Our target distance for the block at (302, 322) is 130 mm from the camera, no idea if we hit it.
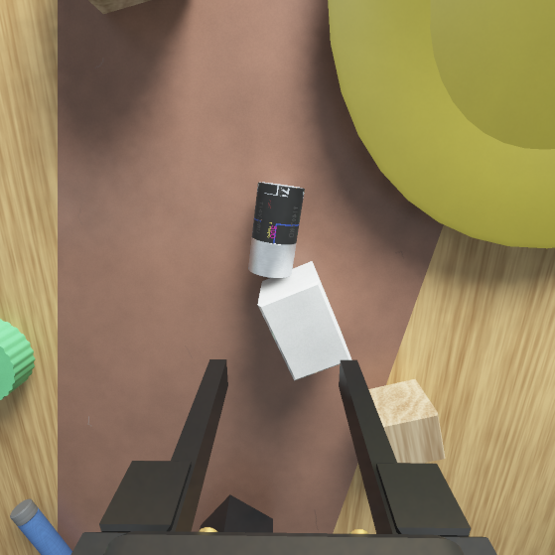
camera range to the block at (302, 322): 169 mm
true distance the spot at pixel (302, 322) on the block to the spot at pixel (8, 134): 197 mm
